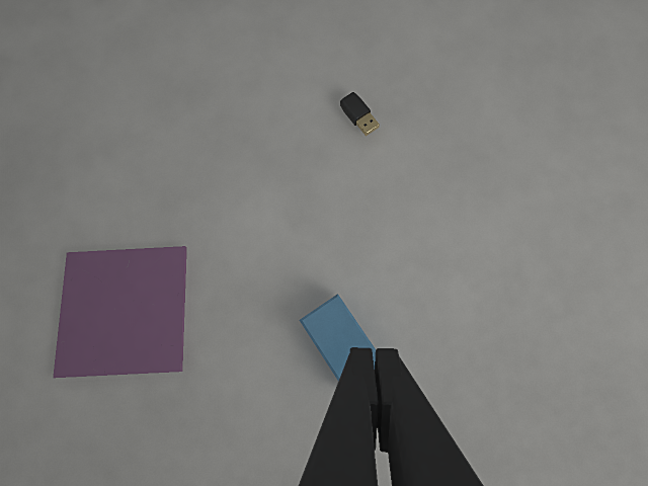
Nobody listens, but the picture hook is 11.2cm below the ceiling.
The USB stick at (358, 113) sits 27.6cm from the camera.
